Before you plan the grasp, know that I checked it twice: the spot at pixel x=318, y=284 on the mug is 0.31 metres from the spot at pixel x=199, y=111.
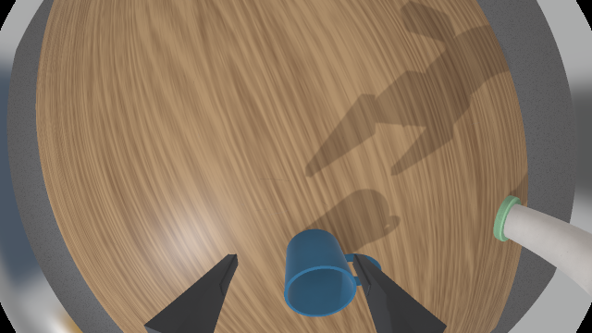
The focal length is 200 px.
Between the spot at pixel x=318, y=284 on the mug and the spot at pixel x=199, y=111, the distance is 0.31 metres.
